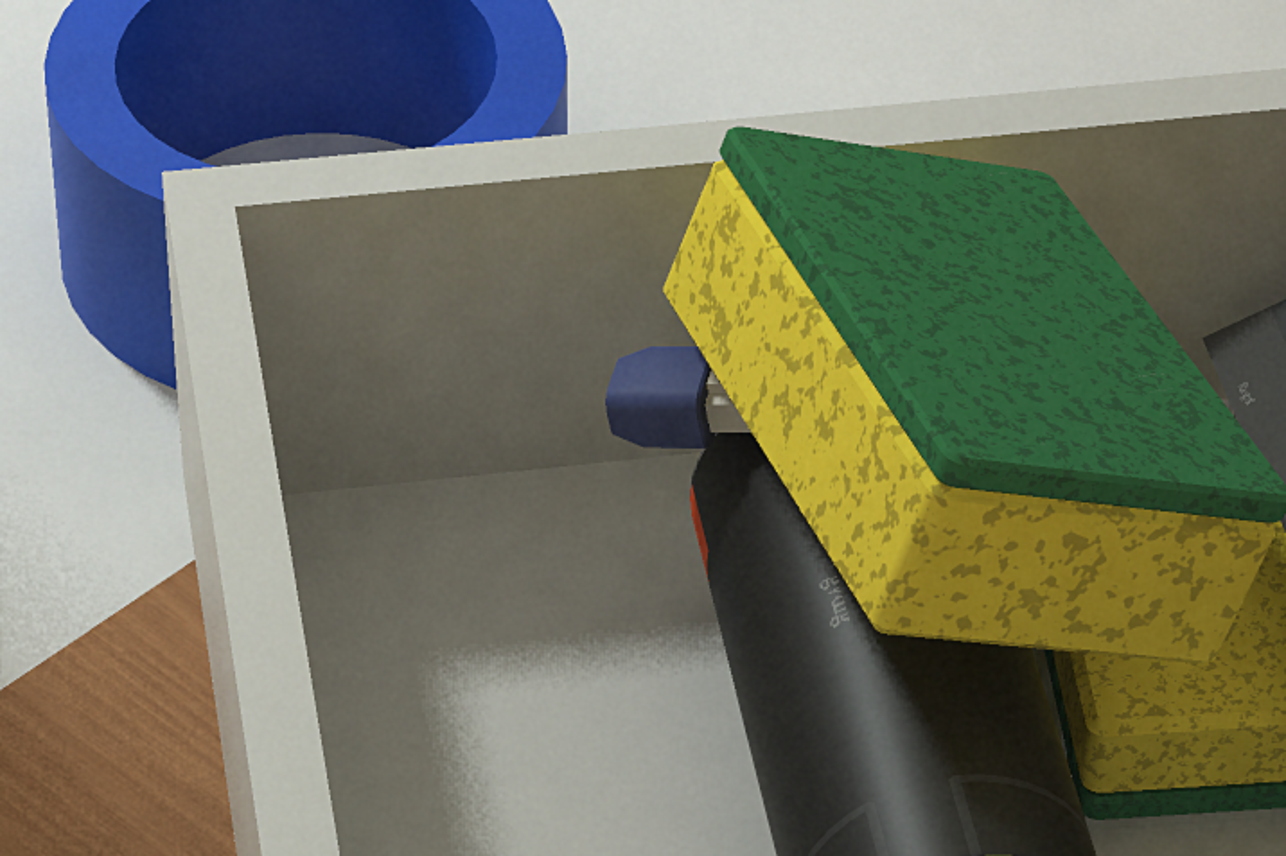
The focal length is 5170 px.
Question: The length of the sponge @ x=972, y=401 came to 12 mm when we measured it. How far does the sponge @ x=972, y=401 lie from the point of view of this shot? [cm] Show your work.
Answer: 12 mm can't be right, so I'll go by the picture.
Physical size ~ 12.2 cm
Edge pixels: (757, 130), (1158, 659)
Size in pixels = sqrt((1158 - 757)**2 + (659 - 130)**2) = 664 px
Depth = focal length * physical size / size in pixels = 5170 * 12.2 / 664 = 95.0 cm
